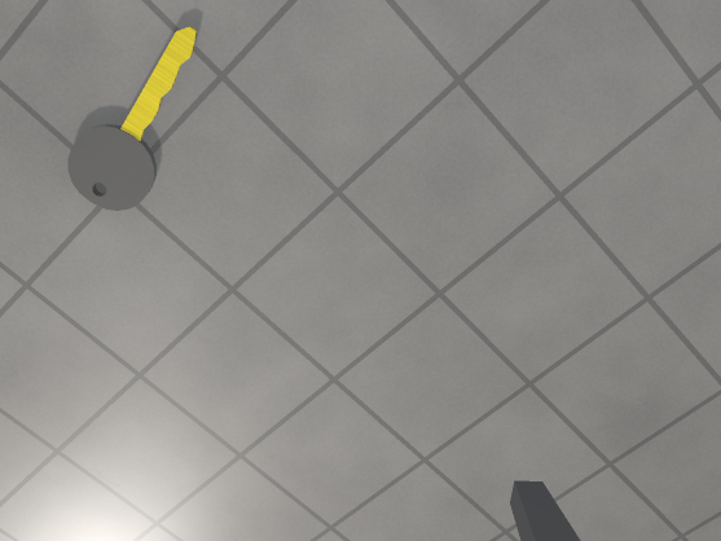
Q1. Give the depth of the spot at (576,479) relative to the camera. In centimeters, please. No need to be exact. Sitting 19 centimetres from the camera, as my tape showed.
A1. 19 centimetres.

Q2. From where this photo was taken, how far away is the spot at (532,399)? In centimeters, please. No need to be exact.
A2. About 18 centimetres.

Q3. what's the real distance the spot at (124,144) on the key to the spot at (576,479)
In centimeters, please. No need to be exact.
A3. About 14 centimetres.

